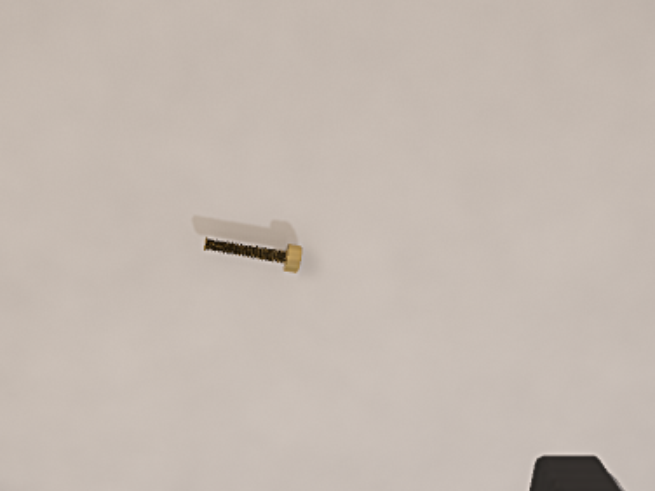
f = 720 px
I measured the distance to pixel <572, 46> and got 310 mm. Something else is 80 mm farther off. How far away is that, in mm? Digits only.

390

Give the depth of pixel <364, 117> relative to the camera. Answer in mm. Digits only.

313

